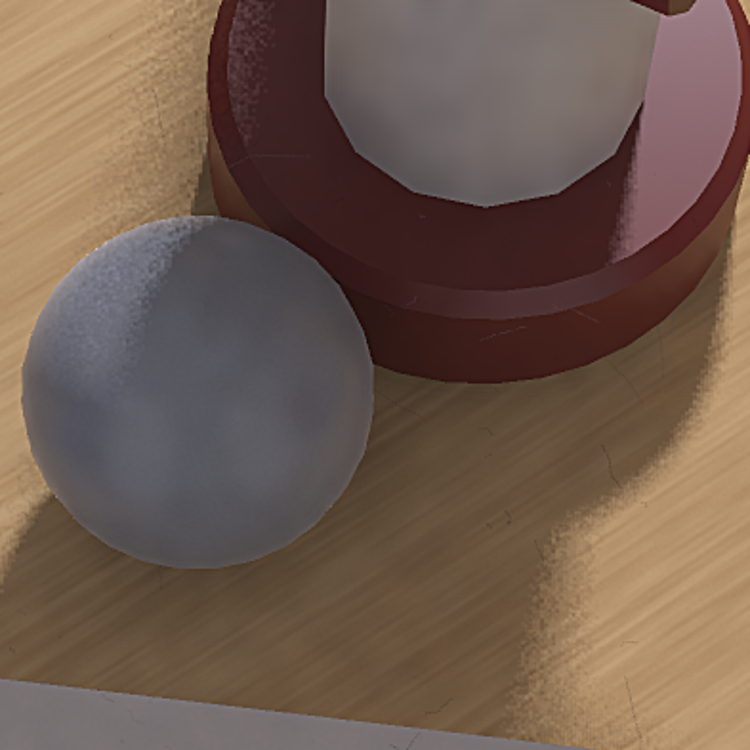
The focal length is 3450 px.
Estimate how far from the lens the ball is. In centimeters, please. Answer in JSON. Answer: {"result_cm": 62}
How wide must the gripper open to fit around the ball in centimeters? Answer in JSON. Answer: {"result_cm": 6.5}
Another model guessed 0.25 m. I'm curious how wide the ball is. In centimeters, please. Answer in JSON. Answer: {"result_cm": 6.5}
